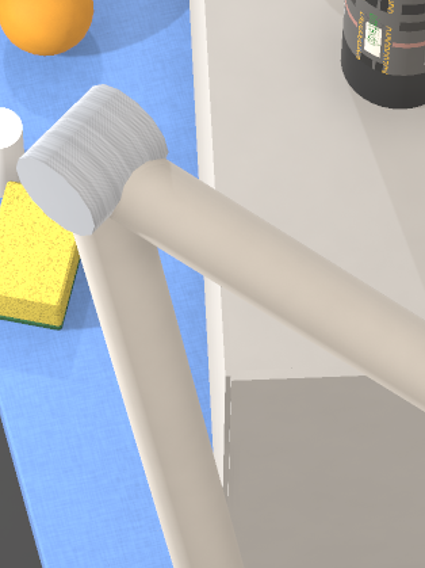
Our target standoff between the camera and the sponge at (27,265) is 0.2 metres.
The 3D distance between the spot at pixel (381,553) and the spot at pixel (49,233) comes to 0.4 metres.
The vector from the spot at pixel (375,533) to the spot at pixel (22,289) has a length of 0.3 metres.
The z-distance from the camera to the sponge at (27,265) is 2.5 metres.
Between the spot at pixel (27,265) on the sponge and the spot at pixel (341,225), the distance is 0.4 metres.
